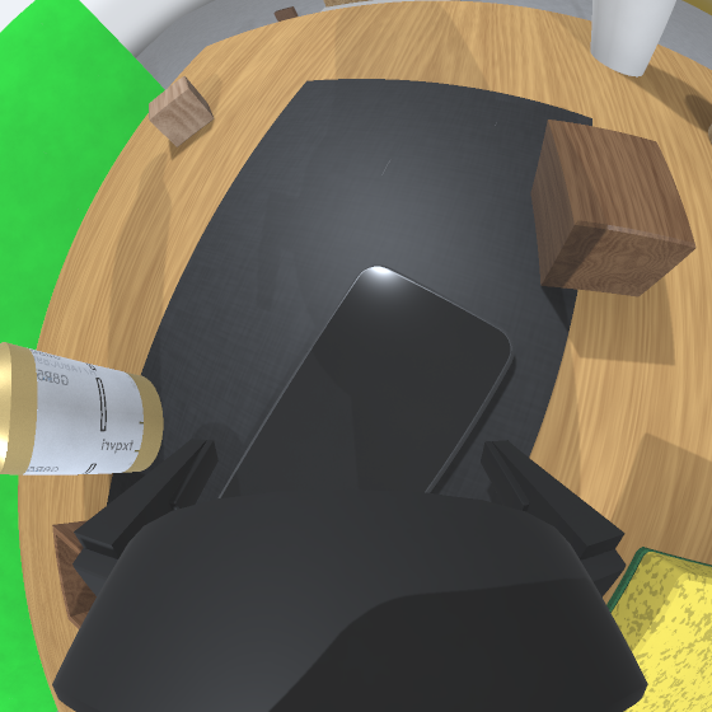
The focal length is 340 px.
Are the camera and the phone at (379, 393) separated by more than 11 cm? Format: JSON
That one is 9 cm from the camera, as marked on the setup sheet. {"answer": false}
